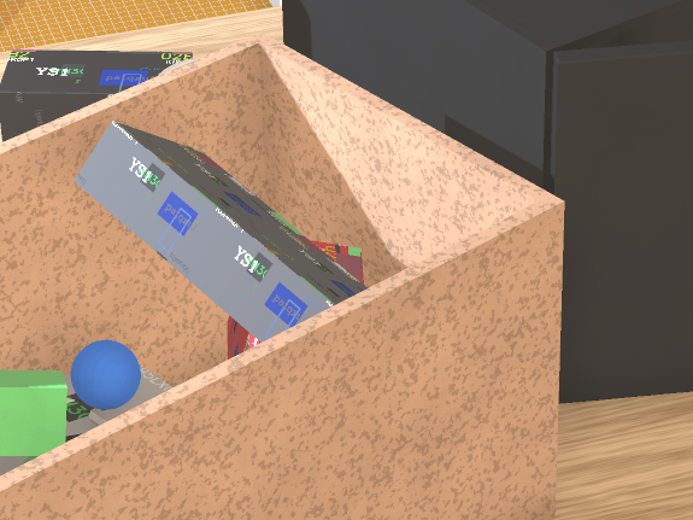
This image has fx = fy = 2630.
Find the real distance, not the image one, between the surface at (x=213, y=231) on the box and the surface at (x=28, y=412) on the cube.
Estimated: 0.14 metres.

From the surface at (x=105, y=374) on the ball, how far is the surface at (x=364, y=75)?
Around 0.31 metres.

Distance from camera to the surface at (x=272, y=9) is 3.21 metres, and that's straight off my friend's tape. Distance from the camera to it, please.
That's given as 3.21 metres.

